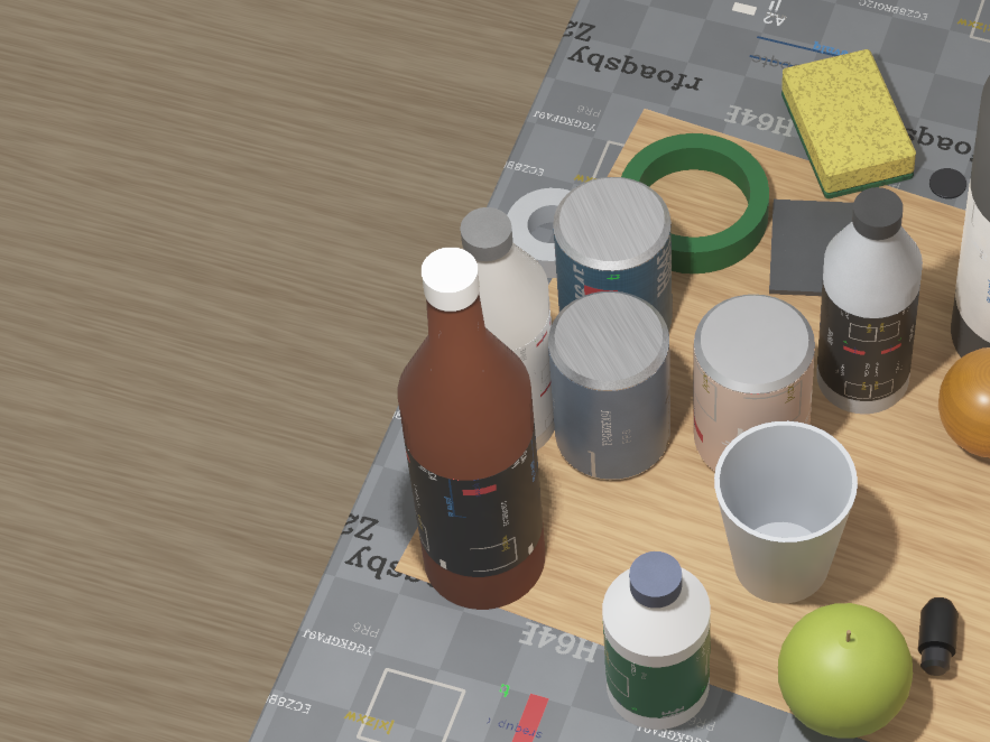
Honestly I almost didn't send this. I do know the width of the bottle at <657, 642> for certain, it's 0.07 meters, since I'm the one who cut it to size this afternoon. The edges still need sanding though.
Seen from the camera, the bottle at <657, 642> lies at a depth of 1.85 meters.
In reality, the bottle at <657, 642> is 0.07 meters wide.
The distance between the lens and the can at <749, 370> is 1.96 meters.
